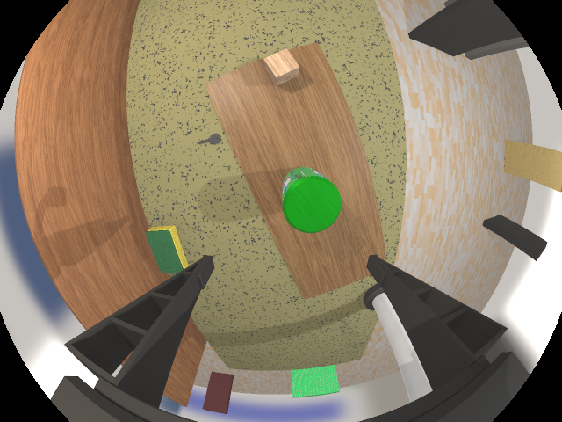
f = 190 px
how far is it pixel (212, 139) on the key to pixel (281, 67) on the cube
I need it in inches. 6.6 inches or so.
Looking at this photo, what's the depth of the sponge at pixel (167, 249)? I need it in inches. Somewhere near 13.4 inches.
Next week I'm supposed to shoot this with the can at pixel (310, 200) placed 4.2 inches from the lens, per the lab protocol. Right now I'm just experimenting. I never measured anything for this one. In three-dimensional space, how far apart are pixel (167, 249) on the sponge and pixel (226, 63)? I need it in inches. About 15.2 inches.
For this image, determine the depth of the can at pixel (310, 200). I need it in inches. Roughly 8.6 inches.
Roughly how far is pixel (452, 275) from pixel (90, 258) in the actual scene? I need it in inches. Looks like 115.5 inches.
